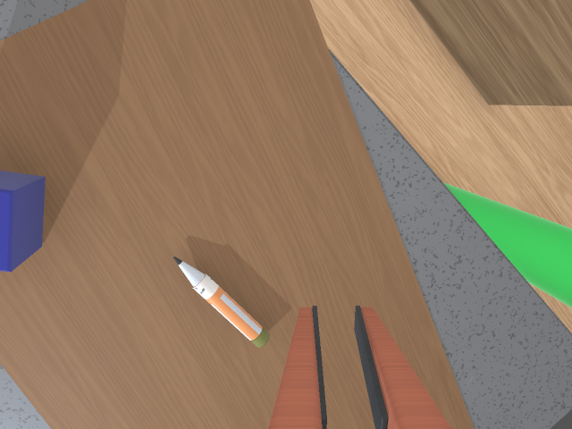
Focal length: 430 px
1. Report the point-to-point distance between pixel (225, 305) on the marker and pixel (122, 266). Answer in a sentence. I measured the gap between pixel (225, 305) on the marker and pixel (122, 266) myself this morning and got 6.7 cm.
As the crow flies, pixel (225, 305) on the marker to pixel (122, 266) is 6.7 cm.
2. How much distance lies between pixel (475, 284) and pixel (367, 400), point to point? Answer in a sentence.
The distance from pixel (475, 284) to pixel (367, 400) is 11.5 cm.
